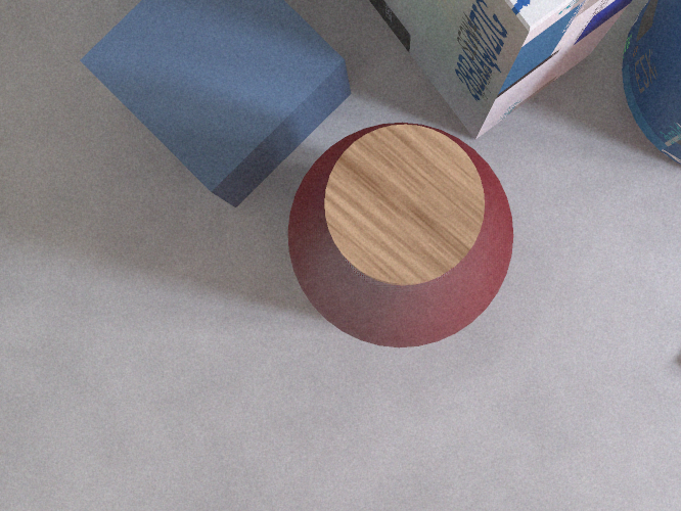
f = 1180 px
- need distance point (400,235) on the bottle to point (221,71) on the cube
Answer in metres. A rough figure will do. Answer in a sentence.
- Measured point to point, point (400,235) on the bottle and point (221,71) on the cube are 0.19 metres apart.
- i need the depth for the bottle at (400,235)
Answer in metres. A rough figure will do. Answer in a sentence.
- Relative to the camera, the bottle at (400,235) sits at a depth of 0.22 metres.
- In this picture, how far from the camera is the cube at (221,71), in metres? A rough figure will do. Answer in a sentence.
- The distance between the lens and the cube at (221,71) is 0.39 metres.
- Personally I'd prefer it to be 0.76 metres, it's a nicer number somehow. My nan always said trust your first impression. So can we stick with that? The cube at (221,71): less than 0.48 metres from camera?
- yes
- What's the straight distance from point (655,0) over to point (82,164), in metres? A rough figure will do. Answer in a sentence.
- Measured point to point, point (655,0) and point (82,164) are 0.22 metres apart.
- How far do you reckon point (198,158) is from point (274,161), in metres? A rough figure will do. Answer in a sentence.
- Measured point to point, point (198,158) and point (274,161) are 0.05 metres apart.
